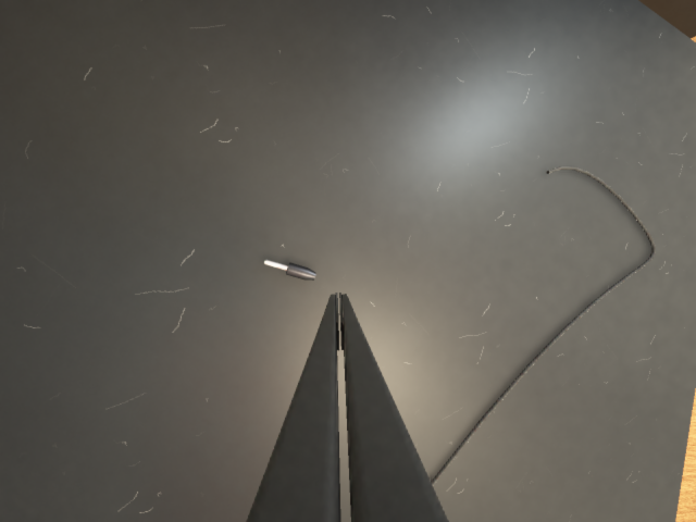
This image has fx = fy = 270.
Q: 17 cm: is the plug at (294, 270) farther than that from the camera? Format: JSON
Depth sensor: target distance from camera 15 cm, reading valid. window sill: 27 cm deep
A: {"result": false}
